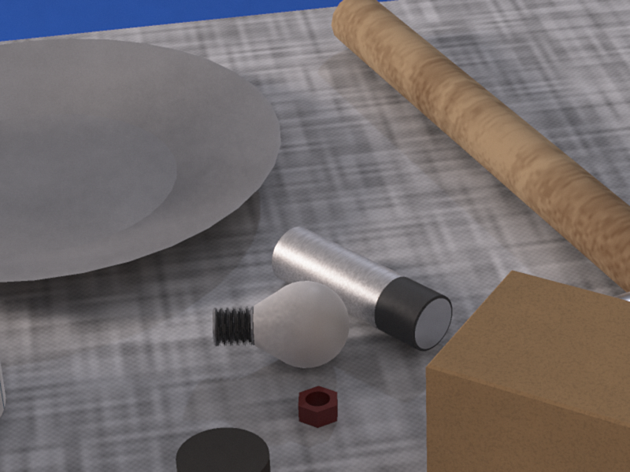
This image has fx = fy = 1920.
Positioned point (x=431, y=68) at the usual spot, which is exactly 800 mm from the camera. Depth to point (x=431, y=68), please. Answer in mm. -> 800 mm
